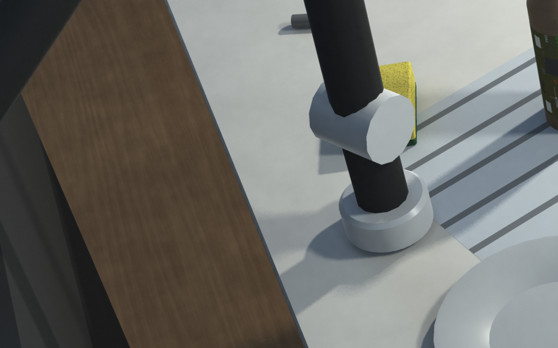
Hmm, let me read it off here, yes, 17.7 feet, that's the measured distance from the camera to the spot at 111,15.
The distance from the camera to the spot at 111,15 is 17.7 feet.
